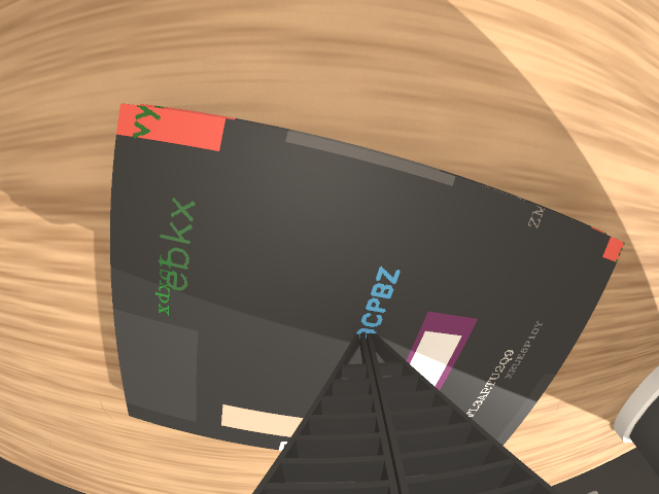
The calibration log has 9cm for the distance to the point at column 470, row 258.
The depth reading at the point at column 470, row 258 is 9cm.
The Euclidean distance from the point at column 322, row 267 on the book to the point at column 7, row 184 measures 12cm.
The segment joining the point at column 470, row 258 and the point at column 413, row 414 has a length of 5cm.
